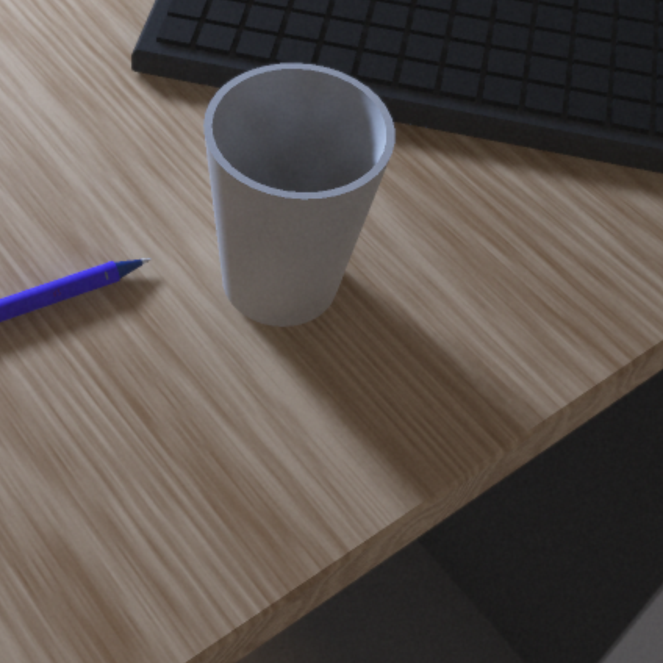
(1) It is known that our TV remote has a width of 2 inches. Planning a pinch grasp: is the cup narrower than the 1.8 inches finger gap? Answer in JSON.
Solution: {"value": false}
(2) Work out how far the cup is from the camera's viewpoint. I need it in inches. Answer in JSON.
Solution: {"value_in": 18.3}
